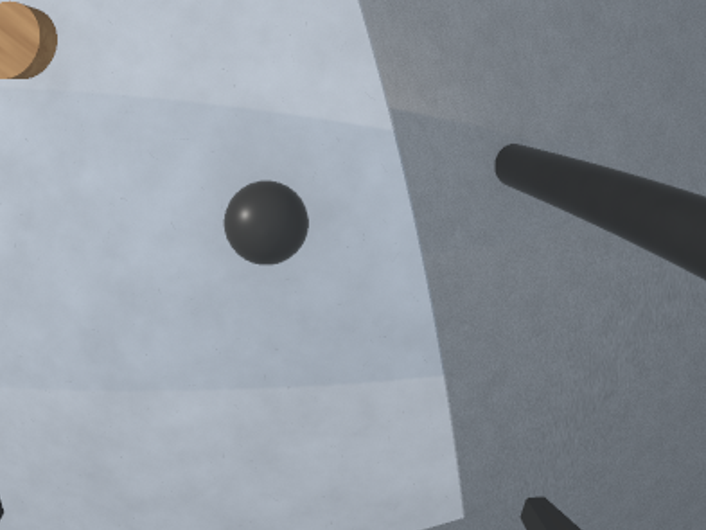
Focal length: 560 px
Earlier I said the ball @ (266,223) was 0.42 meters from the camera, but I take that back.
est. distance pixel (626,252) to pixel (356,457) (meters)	1.01
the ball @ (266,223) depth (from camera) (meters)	0.34
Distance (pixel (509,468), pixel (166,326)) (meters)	1.2
